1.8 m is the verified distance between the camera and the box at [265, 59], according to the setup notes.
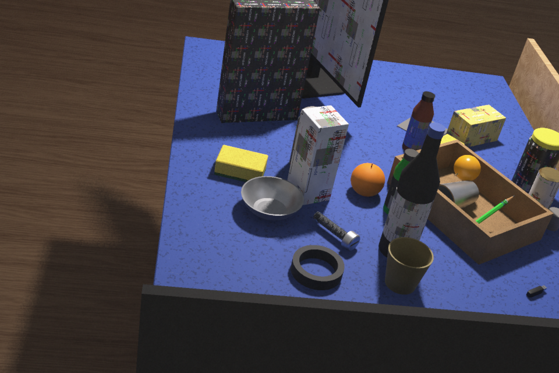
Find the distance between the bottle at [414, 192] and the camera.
About 1.45 m.
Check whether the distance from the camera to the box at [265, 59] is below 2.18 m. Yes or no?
Yes.
